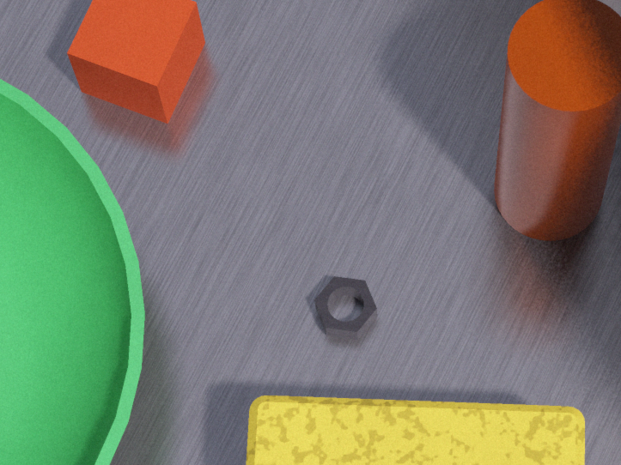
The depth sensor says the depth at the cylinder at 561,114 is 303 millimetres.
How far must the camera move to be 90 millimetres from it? 213 millimetres.
